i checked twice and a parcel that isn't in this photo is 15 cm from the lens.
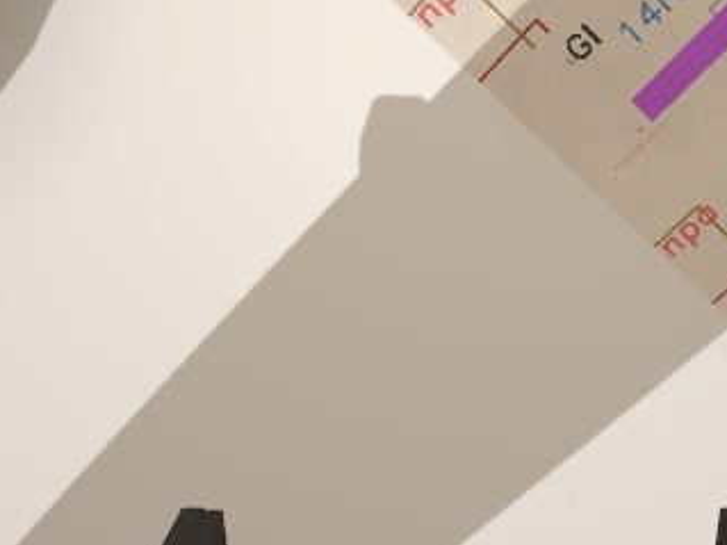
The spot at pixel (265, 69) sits 23 cm from the camera.
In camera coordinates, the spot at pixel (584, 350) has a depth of 24 cm.
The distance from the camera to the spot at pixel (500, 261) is 24 cm.
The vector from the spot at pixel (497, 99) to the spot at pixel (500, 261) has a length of 4 cm.
